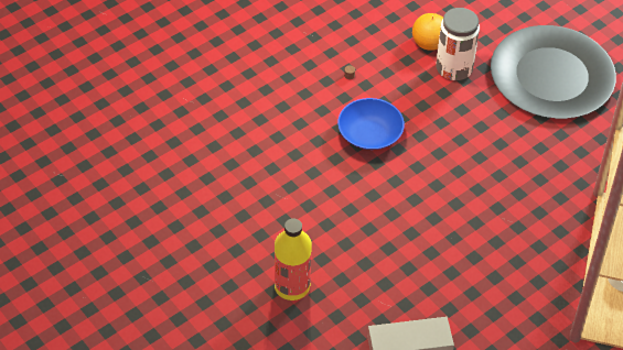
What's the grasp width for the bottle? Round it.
6 cm
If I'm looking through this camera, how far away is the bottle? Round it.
258 cm
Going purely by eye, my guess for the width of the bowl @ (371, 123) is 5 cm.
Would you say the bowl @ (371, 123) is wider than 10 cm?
Yes
